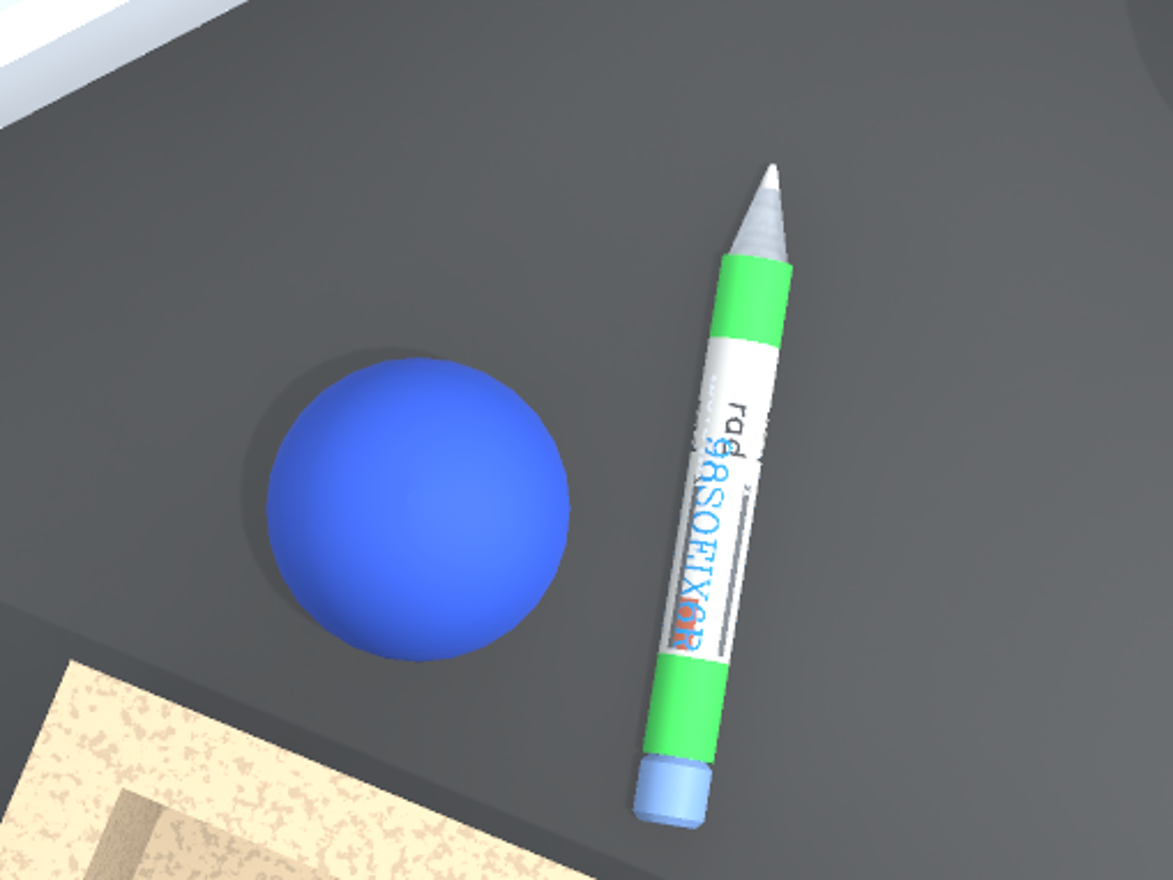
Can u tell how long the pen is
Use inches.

3.3 inches

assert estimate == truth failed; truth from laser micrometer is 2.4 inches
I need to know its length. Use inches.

2.4 inches

